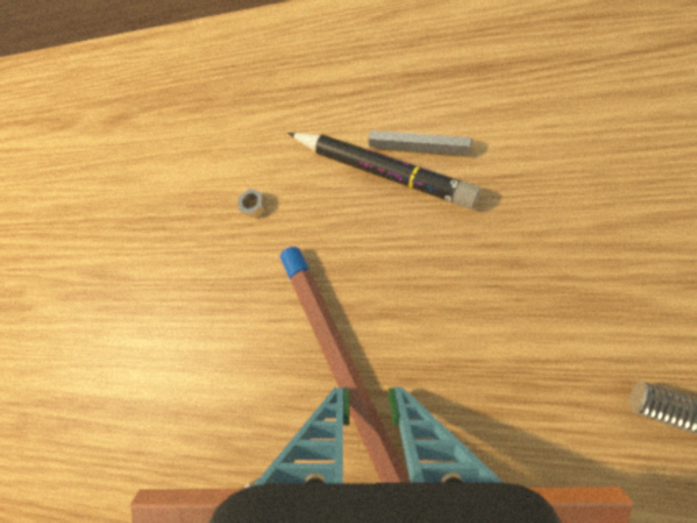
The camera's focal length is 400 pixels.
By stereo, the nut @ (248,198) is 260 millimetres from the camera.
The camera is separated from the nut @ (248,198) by 260 millimetres.
